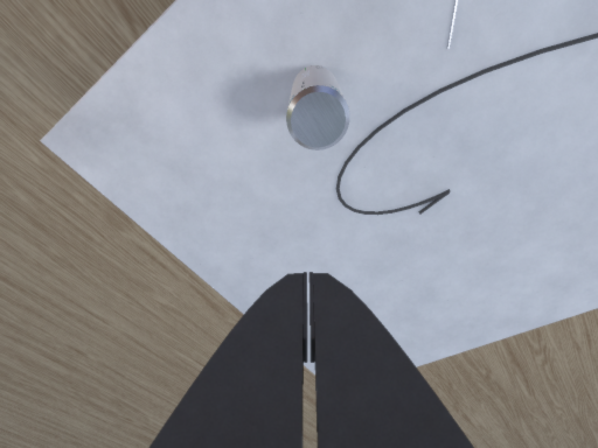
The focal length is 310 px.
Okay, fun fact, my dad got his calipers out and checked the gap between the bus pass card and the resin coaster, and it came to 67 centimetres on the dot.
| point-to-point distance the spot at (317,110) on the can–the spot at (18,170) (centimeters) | 167.1 |
